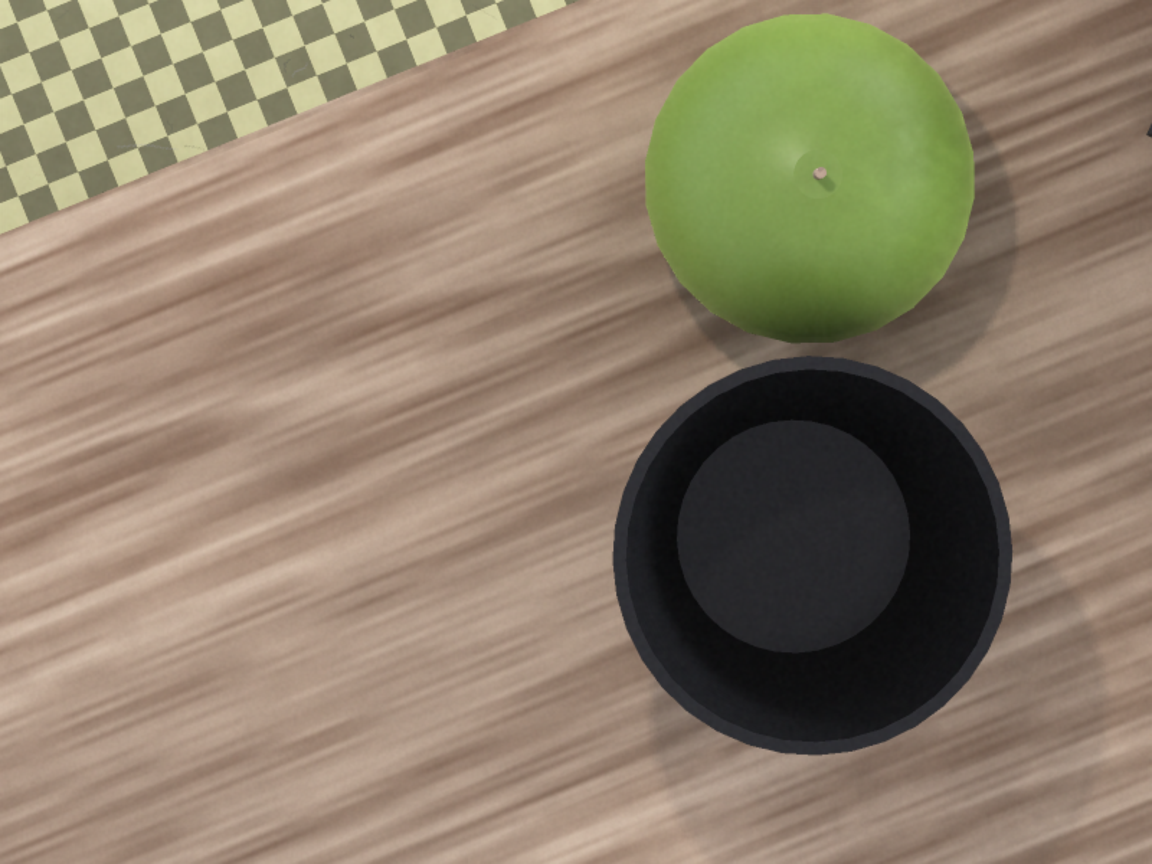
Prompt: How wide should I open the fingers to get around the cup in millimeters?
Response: 89 mm

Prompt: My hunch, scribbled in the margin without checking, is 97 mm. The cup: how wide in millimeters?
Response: 89 mm

